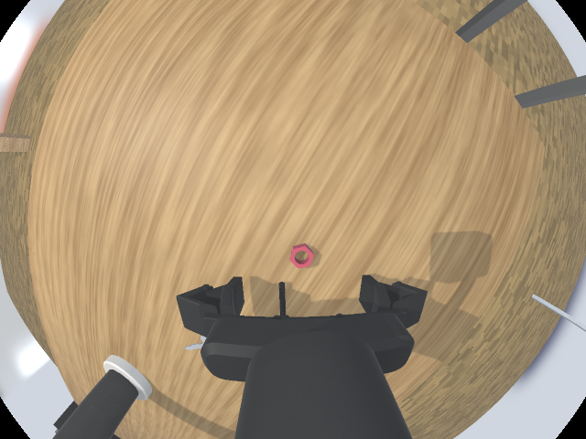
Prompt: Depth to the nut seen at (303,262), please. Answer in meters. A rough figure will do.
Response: 0.16

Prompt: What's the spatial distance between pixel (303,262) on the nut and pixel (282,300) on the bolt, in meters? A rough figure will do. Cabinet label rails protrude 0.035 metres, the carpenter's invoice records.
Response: 0.04

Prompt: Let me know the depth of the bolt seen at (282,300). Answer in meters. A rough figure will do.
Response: 0.16

